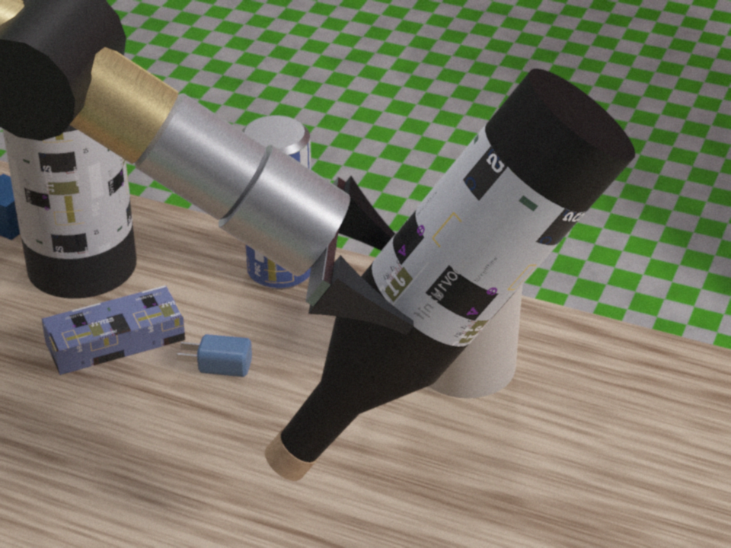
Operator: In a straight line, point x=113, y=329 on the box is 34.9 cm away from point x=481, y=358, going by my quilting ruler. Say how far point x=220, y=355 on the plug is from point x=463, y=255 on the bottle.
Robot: 40.8 cm
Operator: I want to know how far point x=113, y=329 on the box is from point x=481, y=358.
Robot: 34.9 cm
